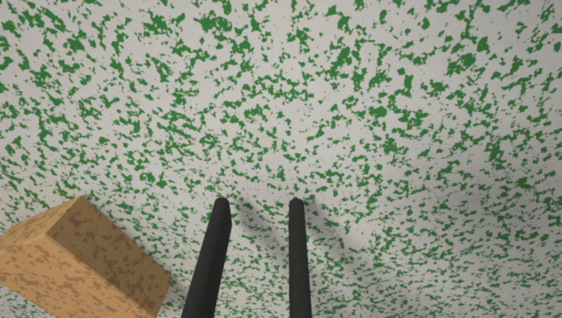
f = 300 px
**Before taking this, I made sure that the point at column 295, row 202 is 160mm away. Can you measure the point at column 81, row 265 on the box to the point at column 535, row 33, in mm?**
256 millimeters.

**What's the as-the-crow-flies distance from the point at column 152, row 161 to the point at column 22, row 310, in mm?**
246 millimeters.

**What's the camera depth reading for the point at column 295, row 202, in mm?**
160 millimeters.

